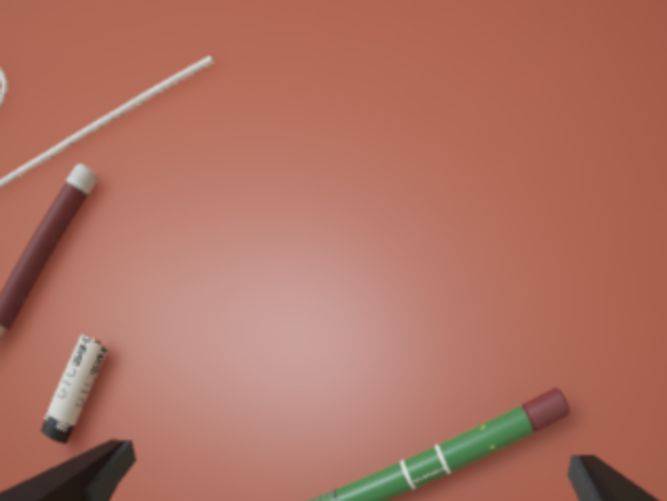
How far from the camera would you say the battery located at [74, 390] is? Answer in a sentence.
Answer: The depth at the battery located at [74, 390] is 9 in.
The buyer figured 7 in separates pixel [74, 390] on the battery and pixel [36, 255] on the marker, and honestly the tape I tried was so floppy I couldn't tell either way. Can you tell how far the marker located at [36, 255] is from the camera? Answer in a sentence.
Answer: The z-distance from the camera to the marker located at [36, 255] is 10 in.
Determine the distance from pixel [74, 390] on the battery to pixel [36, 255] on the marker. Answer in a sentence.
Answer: Measured in 3D, the distance from pixel [74, 390] on the battery to pixel [36, 255] on the marker is 3 in.
